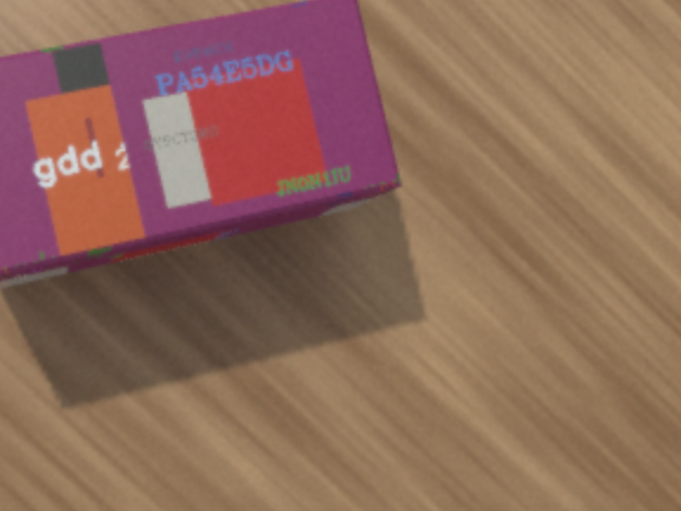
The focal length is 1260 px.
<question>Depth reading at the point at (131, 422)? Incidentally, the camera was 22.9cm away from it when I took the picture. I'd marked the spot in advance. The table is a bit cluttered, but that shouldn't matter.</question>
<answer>22.9cm.</answer>
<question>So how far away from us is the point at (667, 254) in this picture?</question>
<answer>The camera is 25.3cm from the point at (667, 254).</answer>
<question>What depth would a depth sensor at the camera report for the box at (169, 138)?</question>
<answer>19.6cm from the camera.</answer>
